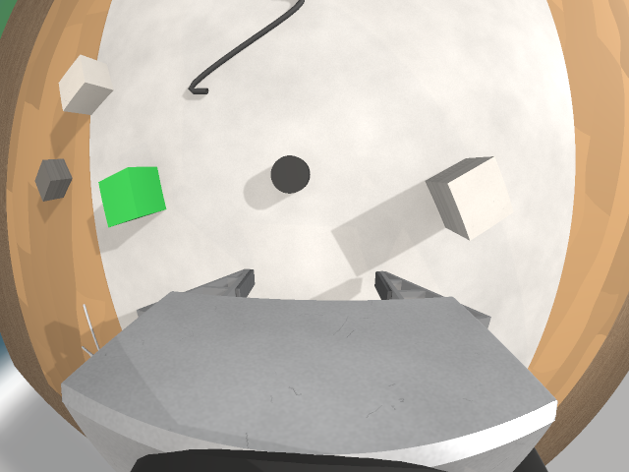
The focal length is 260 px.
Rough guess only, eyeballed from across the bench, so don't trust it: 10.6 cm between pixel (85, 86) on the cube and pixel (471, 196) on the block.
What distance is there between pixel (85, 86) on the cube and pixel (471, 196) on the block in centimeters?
~25.6 cm

